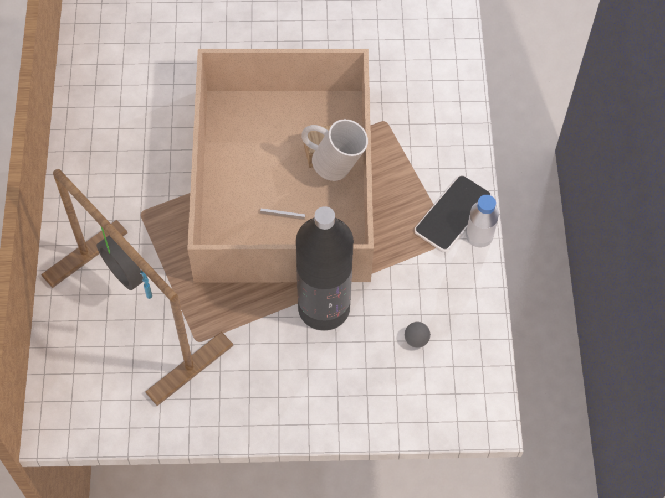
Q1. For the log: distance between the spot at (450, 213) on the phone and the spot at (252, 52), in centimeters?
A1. Roughly 45 centimetres

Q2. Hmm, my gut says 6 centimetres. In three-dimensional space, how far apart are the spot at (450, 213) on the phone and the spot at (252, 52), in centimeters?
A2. Roughly 45 centimetres

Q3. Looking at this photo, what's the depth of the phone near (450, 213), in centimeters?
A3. Roughly 225 centimetres

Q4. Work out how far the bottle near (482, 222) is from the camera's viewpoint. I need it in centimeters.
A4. Roughly 216 centimetres

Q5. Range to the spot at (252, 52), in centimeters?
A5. Roughly 227 centimetres

